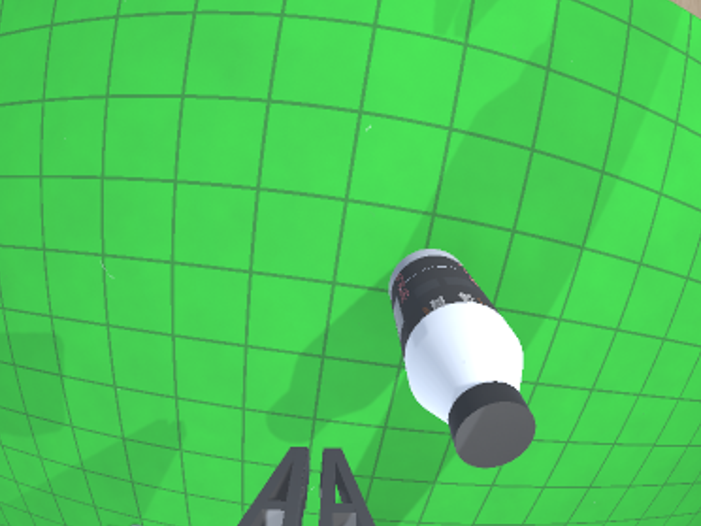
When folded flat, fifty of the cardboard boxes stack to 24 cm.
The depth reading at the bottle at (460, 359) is 16.1 cm.
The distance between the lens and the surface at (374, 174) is 26.3 cm.
